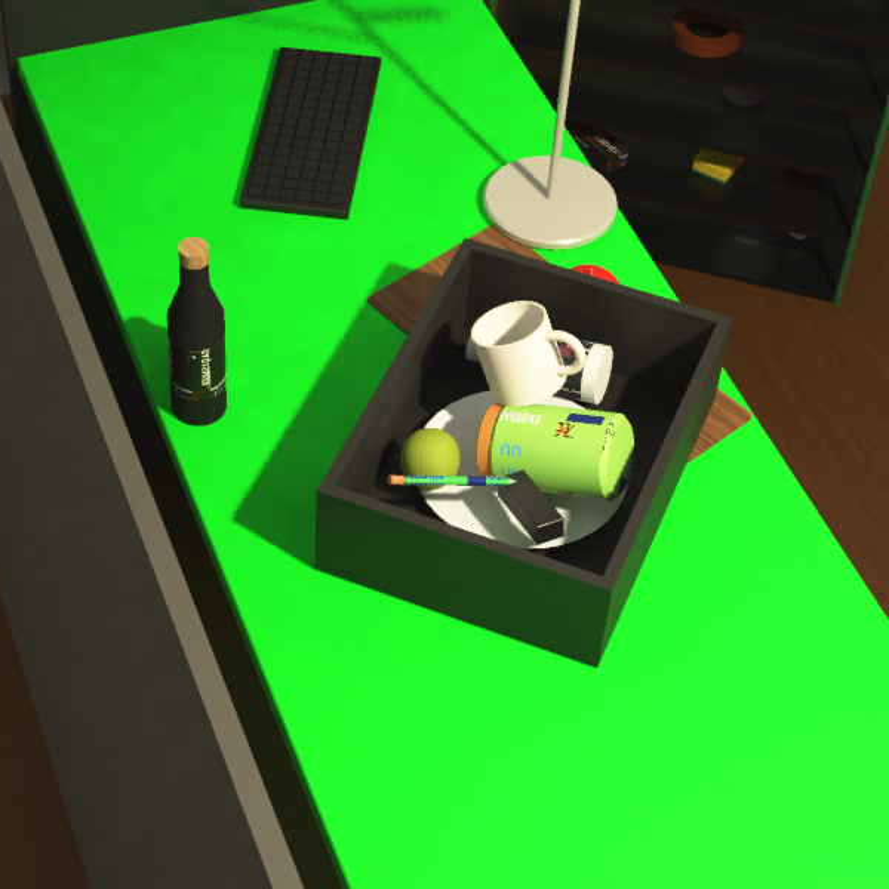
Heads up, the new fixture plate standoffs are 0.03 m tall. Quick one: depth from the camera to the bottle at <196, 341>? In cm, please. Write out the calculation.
Physical span ~ 5.8 cm
Edges: (167, 332), (224, 331)
Span in the image = sqrt((224 - 167)**2 + (332 - 331)**2) = 57 px
Focal length ~ 2150 px
Distance from the camera = focal length * physical span / span in the image = 2150 * 5.8 / 57 = 218.8 cm
